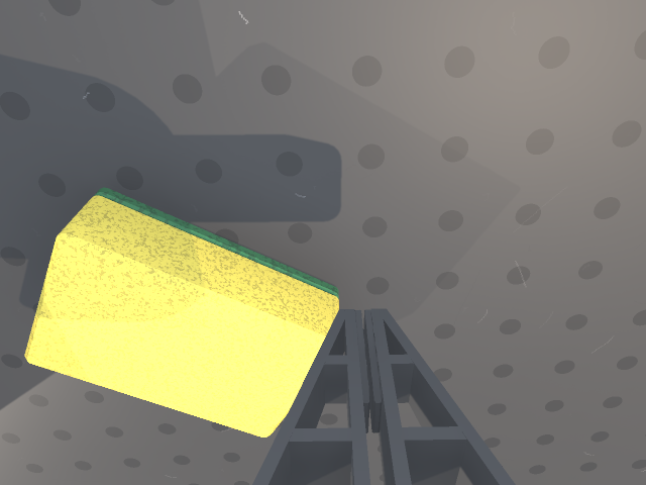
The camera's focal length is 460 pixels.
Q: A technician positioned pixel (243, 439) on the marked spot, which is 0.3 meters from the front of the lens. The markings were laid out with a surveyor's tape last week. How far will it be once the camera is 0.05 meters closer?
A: 0.25 meters
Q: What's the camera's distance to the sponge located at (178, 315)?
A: 0.189 meters
